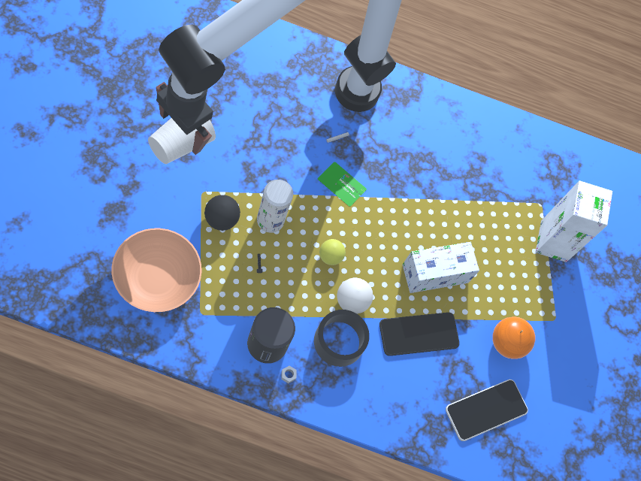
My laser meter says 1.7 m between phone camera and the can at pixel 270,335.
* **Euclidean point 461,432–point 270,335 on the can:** 0.39 m.
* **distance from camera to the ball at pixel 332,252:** 1.84 m.
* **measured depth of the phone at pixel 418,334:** 1.85 m.
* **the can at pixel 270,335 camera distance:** 1.7 m.
